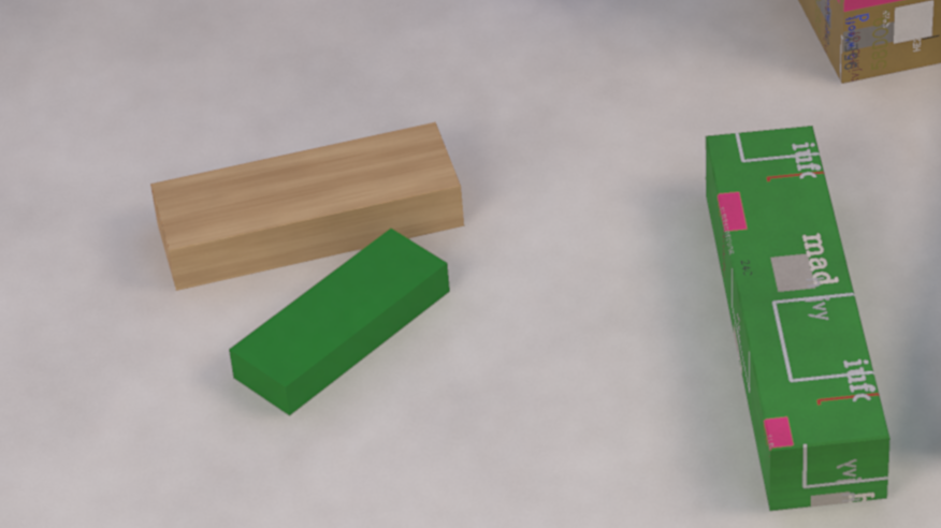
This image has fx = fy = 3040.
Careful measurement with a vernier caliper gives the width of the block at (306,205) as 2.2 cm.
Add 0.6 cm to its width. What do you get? That would be 2.8 cm.
